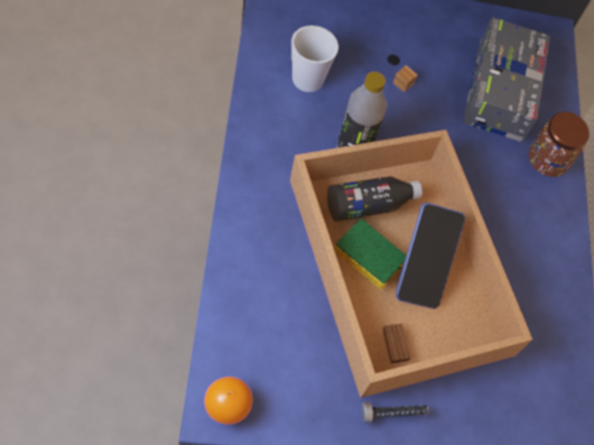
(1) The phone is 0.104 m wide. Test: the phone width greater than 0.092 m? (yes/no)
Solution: yes
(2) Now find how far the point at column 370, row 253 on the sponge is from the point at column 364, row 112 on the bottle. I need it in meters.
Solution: 0.301
